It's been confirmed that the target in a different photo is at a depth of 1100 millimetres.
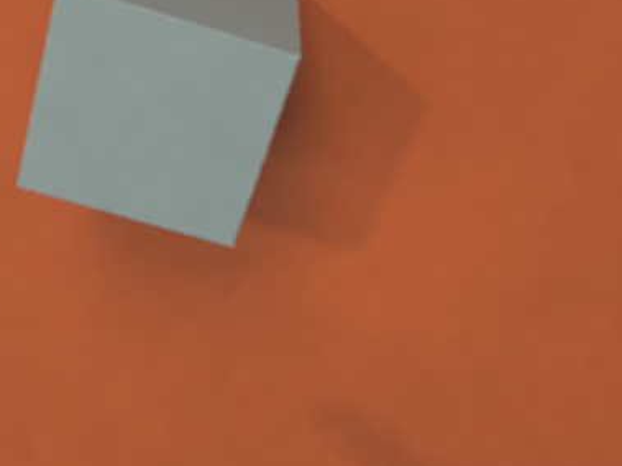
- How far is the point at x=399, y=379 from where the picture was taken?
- 257 millimetres
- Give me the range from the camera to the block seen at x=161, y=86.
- 159 millimetres
